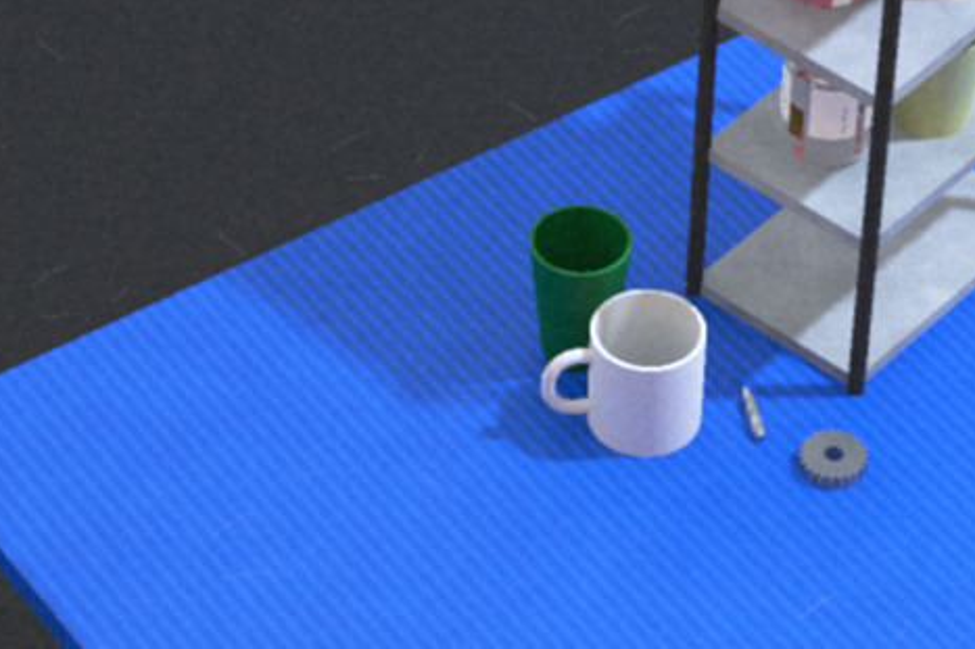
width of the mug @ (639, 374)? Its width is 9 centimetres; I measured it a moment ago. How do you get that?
True size ≈ 9.0 cm (given)
So the width is 9.0 cm.
